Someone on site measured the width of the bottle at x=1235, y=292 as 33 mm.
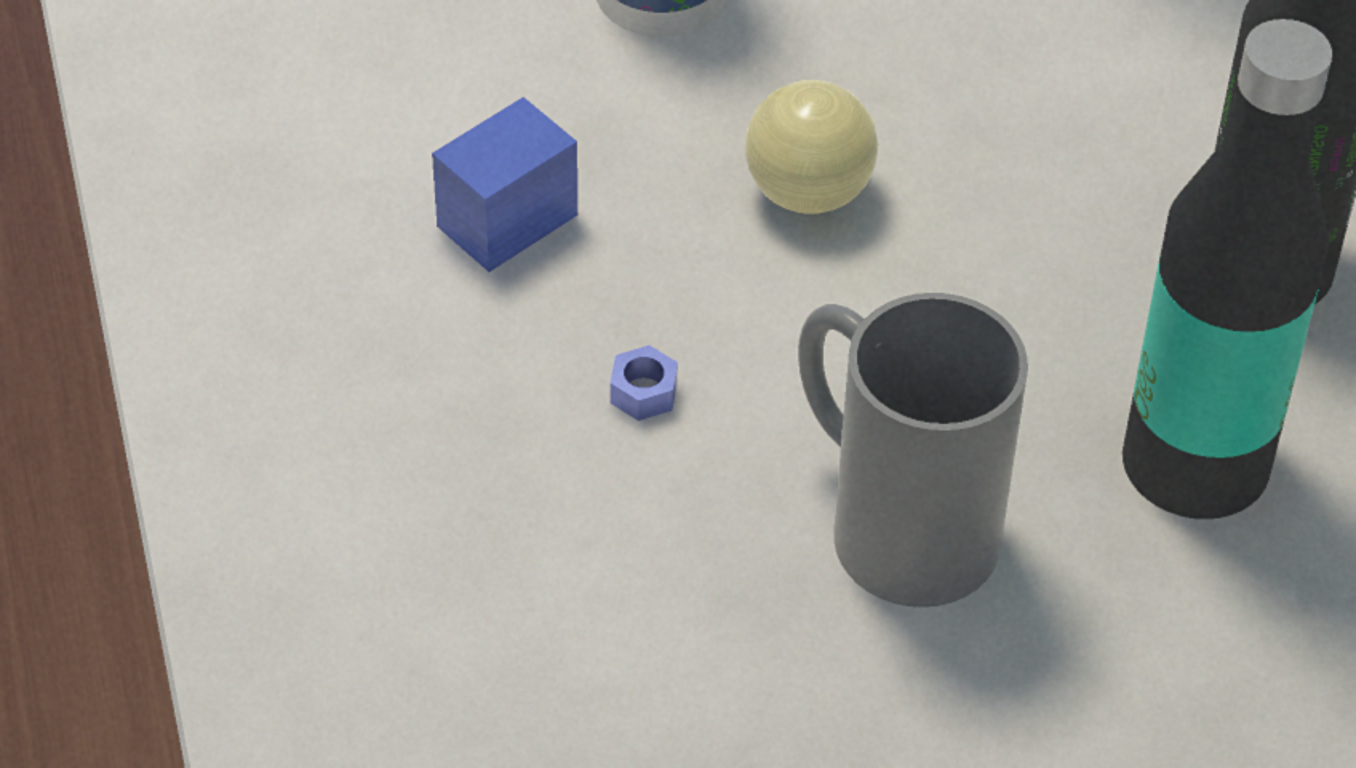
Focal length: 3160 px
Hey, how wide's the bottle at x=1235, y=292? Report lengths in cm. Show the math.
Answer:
Physical size ≈ 3.3 cm (from the question)
There's nothing to calculate: the width is 3.3 cm.
